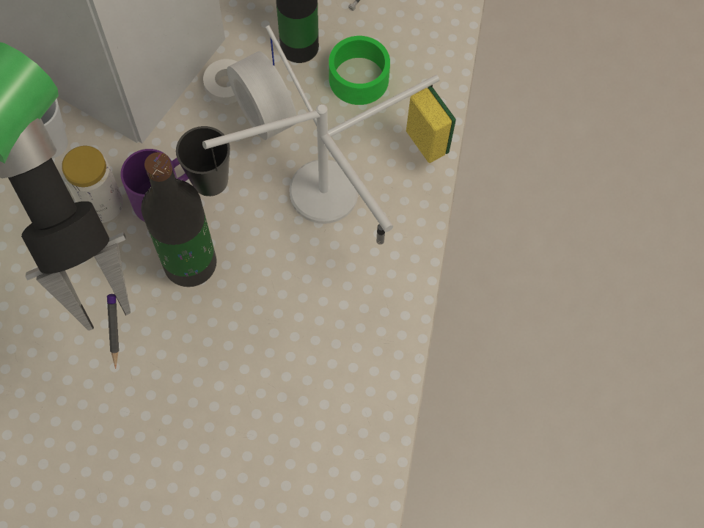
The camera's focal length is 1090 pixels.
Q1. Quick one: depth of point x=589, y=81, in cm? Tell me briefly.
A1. 261.2 centimetres or so.

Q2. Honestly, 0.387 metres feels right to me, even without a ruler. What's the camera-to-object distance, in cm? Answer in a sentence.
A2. It's about 261.2 centimetres away.

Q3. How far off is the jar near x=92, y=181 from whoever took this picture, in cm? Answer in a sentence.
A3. Its depth is about 145.6 centimetres.

